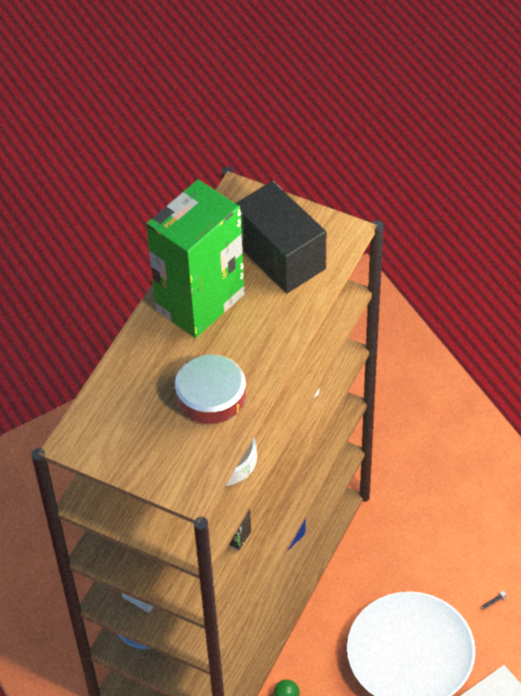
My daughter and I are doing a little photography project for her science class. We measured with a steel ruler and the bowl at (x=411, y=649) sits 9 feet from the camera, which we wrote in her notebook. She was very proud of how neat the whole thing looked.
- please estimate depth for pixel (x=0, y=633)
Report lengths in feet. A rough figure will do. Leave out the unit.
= 9
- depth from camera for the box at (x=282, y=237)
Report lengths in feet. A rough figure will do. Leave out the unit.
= 7
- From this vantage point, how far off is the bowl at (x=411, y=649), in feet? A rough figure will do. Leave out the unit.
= 9
